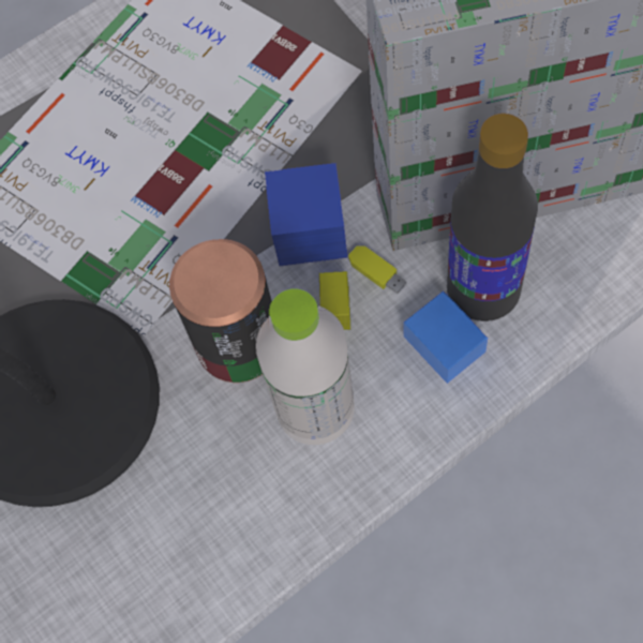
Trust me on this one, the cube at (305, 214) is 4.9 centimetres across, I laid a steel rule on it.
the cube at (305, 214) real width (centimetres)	4.9
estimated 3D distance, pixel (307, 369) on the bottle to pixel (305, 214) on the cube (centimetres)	16.5
